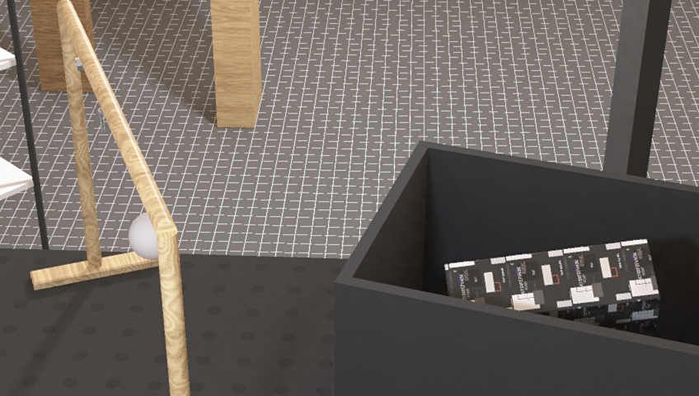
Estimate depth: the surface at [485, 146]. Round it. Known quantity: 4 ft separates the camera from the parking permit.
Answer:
~13 ft
